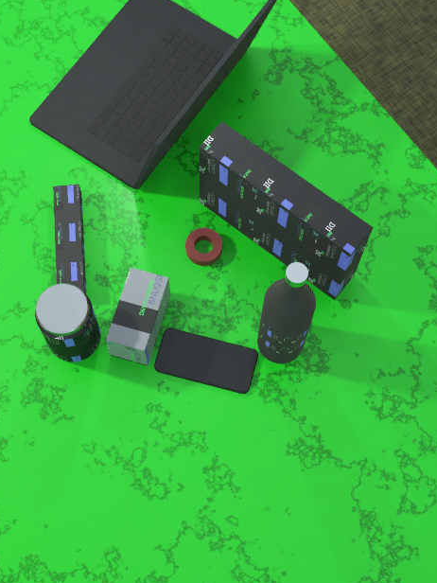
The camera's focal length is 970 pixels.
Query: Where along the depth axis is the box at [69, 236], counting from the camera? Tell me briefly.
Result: It's 1.6 metres away.
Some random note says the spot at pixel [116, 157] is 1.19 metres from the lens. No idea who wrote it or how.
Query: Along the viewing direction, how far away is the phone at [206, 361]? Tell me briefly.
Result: It's roughly 1.56 metres from the lens.
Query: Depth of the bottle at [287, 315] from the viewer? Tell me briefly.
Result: It's roughly 1.38 metres from the lens.
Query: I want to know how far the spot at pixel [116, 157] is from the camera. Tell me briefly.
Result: 1.68 metres or so.
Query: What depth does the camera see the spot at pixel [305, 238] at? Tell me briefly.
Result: Approximately 1.49 metres.
